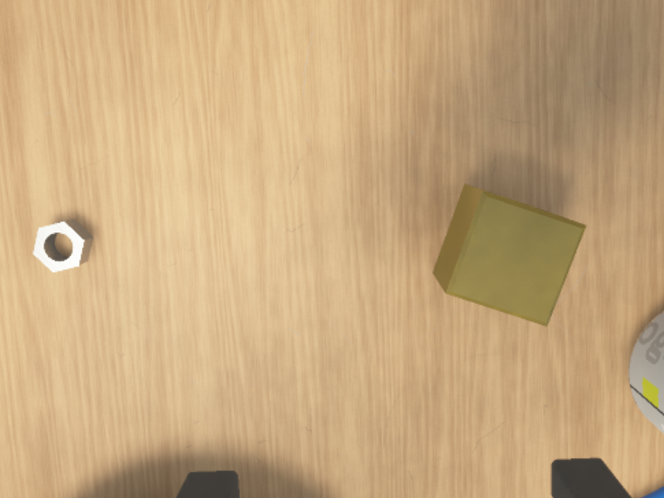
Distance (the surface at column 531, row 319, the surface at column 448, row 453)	7.3 cm
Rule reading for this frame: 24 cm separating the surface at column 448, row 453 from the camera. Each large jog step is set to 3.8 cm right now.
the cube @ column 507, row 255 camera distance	19.3 cm
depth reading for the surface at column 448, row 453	24 cm
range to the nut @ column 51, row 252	22.6 cm
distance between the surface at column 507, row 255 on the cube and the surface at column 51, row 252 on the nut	15.5 cm
